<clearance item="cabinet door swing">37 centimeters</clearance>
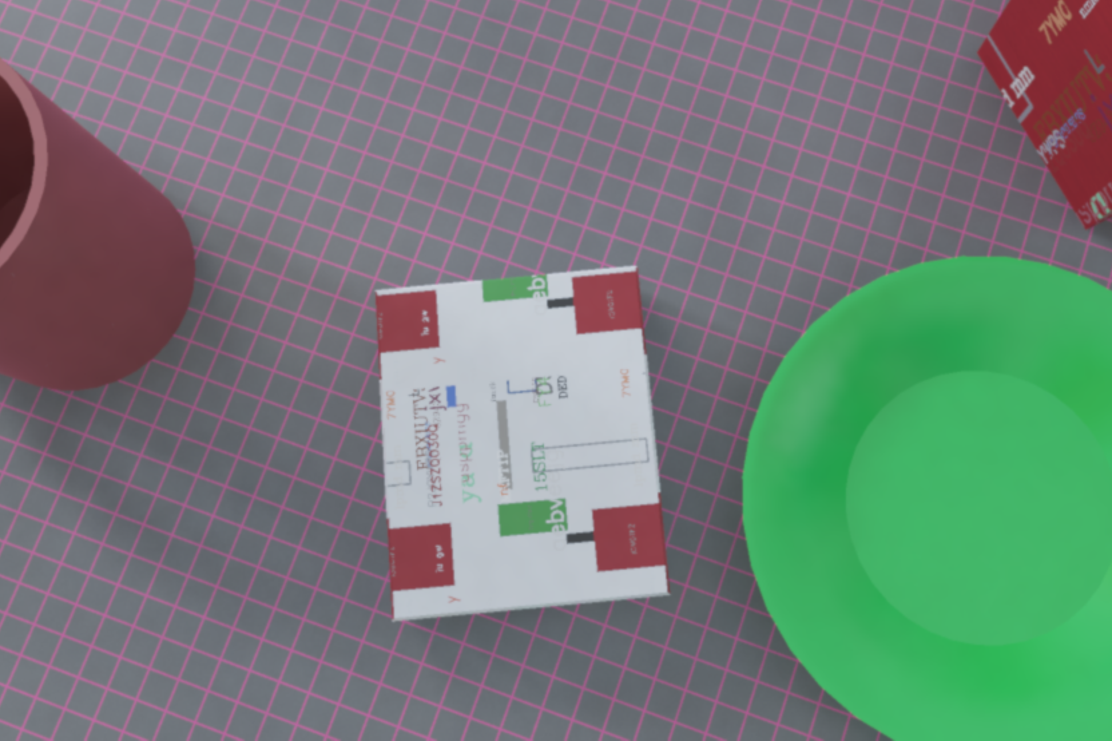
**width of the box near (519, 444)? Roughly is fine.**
7 centimeters.

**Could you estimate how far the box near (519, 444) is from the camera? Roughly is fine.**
35 centimeters.

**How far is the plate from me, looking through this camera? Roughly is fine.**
37 centimeters.

